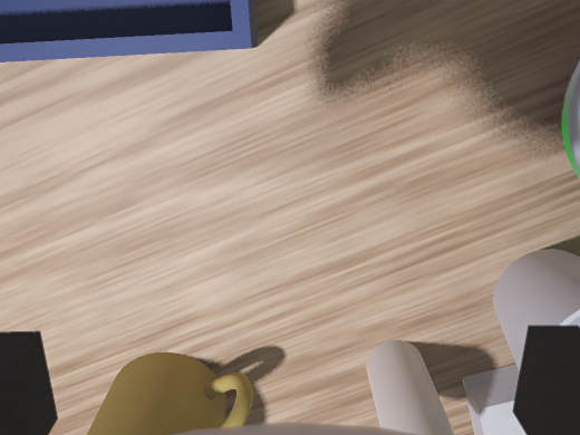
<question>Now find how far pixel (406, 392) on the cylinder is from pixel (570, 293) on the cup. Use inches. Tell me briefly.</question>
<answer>Looks like 4.1 inches.</answer>
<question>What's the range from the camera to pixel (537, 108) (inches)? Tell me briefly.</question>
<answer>Looks like 11.3 inches.</answer>
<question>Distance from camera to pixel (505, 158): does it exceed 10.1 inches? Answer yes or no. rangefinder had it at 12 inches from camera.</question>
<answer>Yes.</answer>
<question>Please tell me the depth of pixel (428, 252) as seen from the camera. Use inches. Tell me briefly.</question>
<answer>The depth is 12.8 inches.</answer>
